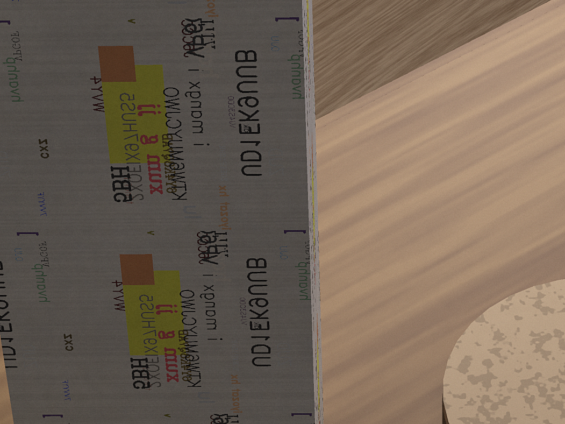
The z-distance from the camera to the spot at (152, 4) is 48cm.
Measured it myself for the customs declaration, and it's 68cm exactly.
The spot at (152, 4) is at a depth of 68cm.
